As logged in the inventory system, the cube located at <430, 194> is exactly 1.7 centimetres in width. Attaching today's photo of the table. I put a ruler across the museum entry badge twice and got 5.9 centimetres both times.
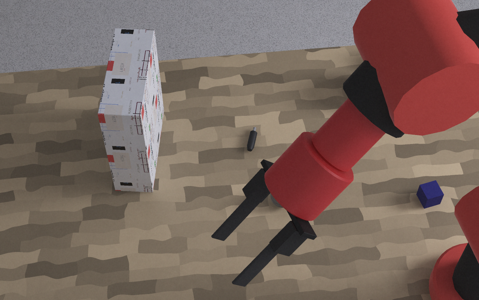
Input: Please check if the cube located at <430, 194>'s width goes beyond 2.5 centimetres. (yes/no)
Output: No
